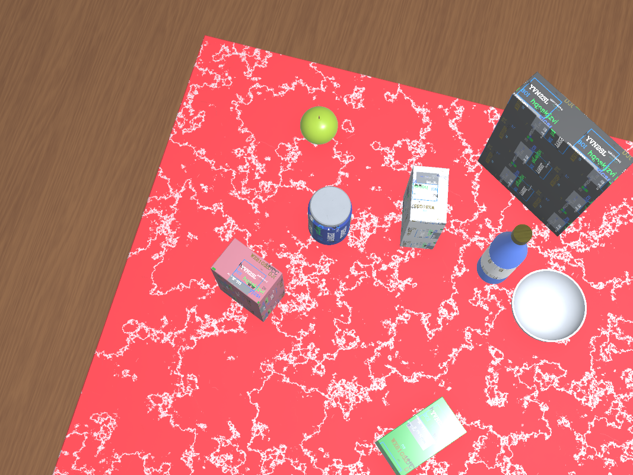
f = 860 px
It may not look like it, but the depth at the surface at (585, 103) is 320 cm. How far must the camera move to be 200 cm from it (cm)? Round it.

120

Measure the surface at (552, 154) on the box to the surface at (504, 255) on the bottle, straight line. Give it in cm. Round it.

21

